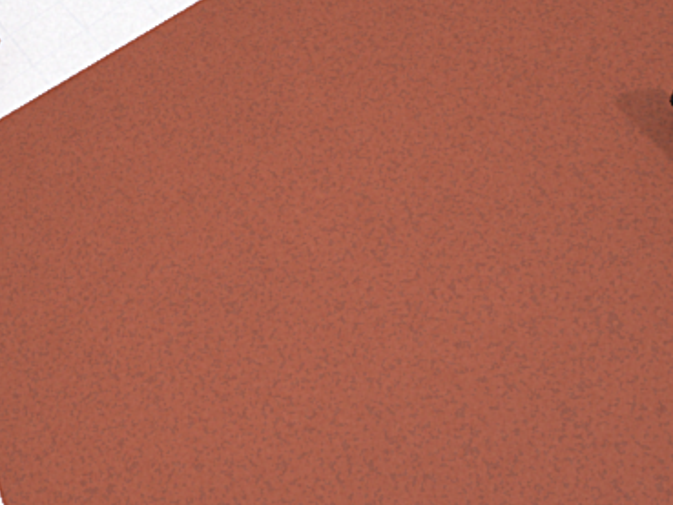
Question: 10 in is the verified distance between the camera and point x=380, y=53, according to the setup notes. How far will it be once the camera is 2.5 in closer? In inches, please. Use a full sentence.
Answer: That would be 7.5 in.

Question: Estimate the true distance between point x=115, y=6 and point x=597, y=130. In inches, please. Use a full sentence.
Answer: The straight-line distance between point x=115, y=6 and point x=597, y=130 is 7.6 in.

